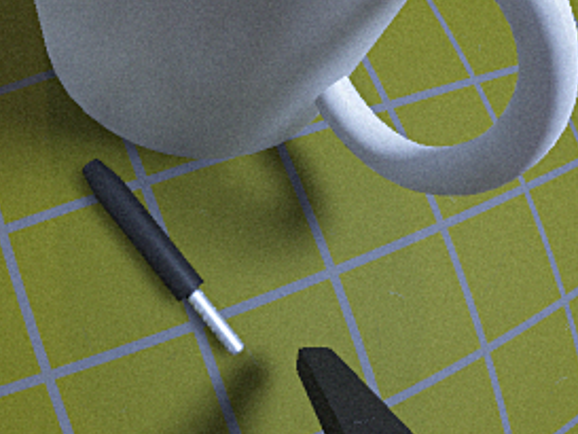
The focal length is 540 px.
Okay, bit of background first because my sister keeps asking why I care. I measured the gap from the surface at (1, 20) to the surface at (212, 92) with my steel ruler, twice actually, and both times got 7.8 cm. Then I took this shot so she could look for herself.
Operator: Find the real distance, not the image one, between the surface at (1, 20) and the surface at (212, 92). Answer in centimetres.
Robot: Straight line: 7.8 cm.
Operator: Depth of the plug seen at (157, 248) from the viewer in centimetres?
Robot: 12.1 cm.
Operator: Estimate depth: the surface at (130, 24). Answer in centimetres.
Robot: 8.4 cm.
